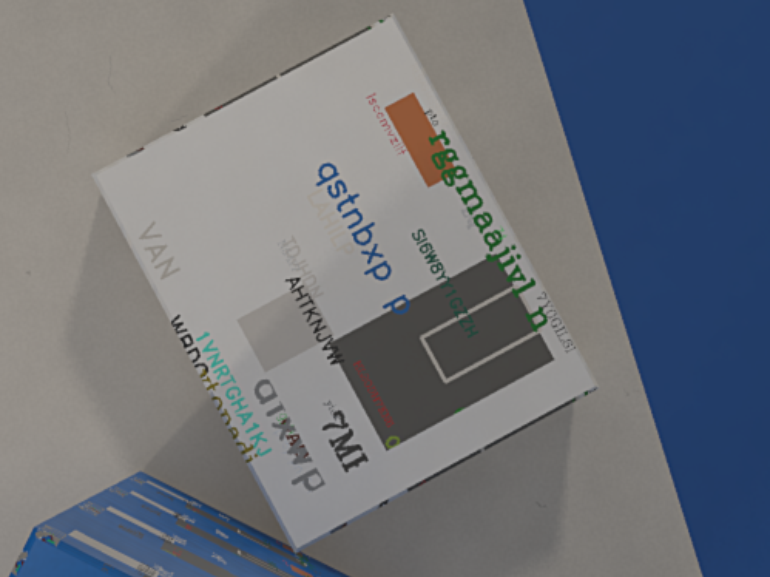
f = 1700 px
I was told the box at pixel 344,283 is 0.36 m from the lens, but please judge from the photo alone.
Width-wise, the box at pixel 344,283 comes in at 0.07 m.
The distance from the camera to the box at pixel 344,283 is 0.346 m.
